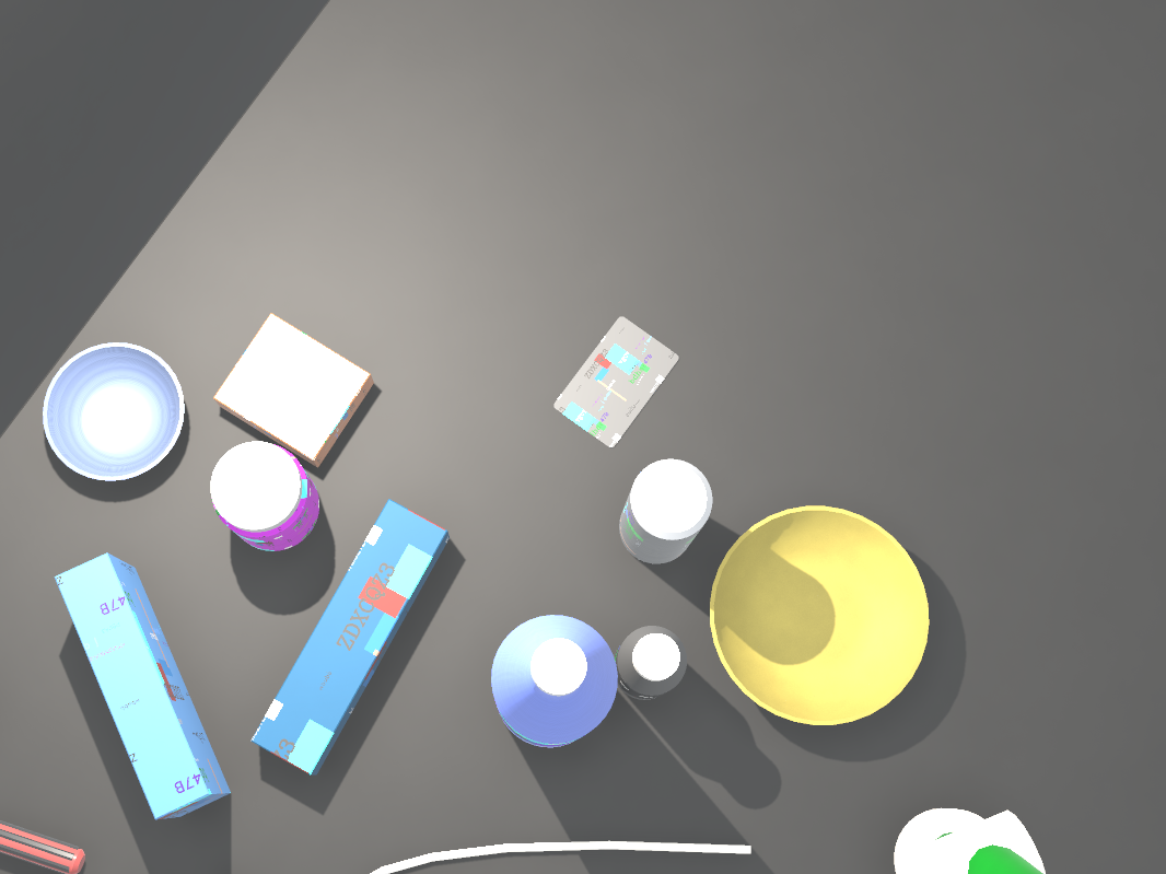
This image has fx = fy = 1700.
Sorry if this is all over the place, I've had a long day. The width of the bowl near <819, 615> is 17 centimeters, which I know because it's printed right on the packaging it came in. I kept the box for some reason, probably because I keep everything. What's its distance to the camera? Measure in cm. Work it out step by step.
Physical size ≈ 17.0 cm (your figure)
Edge pixels: (710, 615), (928, 615)
Size in the image = 928 - 710 = 218 px
Depth = focal length * physical size / size in the image = 1700 * 17.0 / 218 = 132.6 cm
